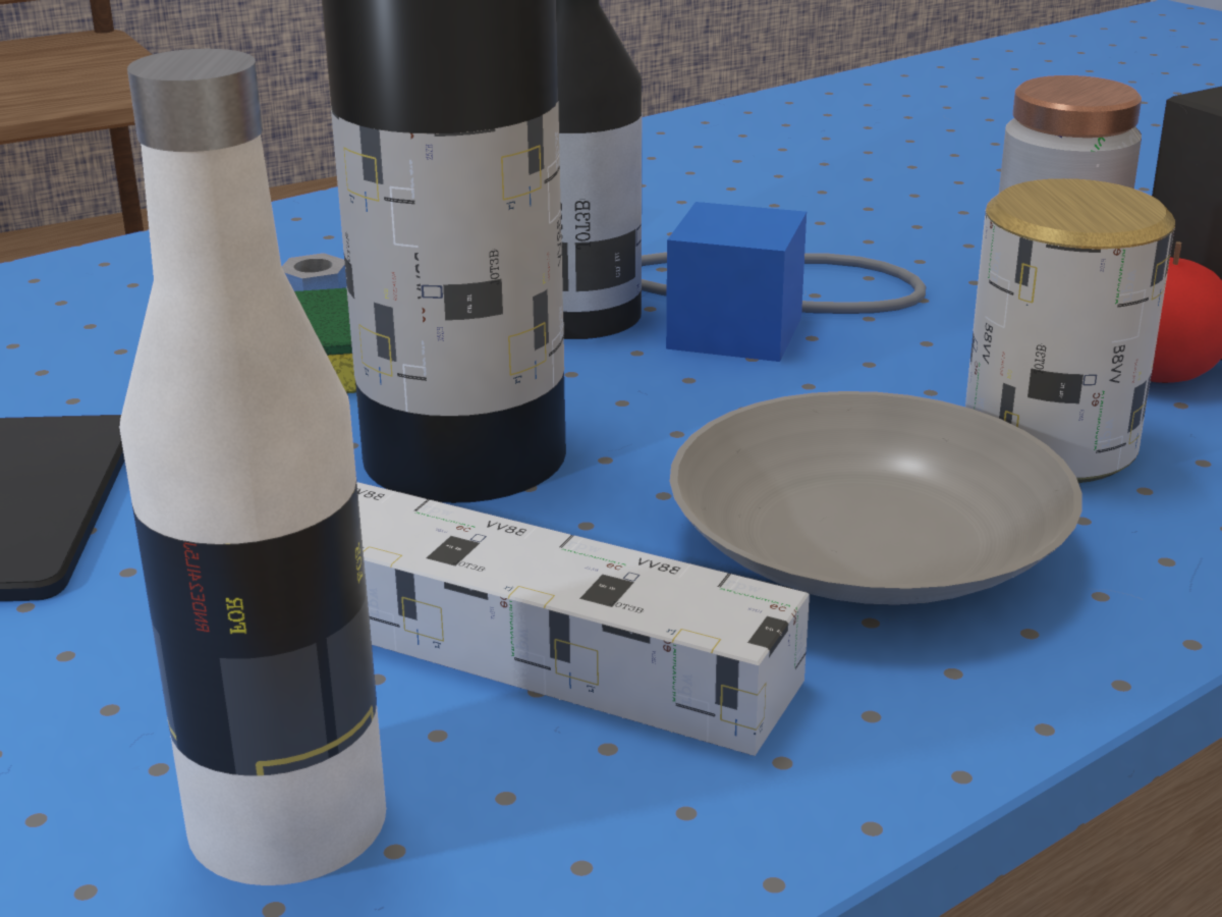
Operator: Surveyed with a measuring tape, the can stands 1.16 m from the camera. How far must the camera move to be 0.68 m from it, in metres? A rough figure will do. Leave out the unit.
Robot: 0.48
